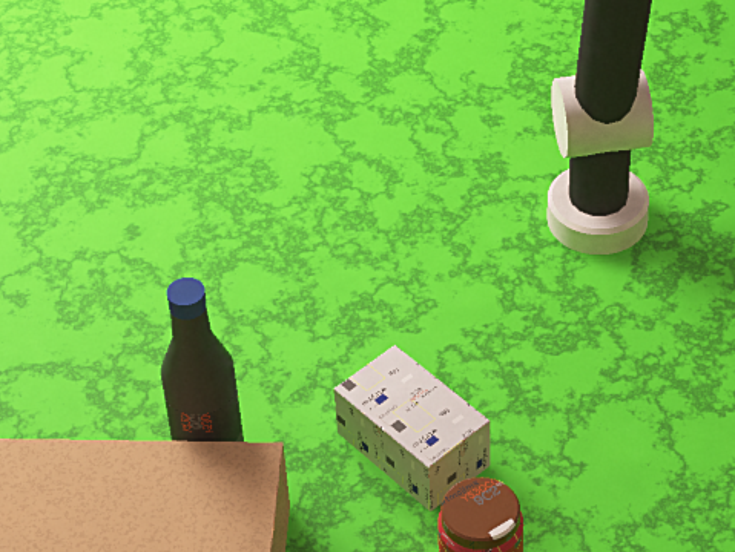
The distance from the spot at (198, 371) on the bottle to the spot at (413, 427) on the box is 0.2 m.
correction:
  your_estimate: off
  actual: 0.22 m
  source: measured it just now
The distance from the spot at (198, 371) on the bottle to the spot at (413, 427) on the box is 0.22 m.
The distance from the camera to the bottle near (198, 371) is 1.97 m.
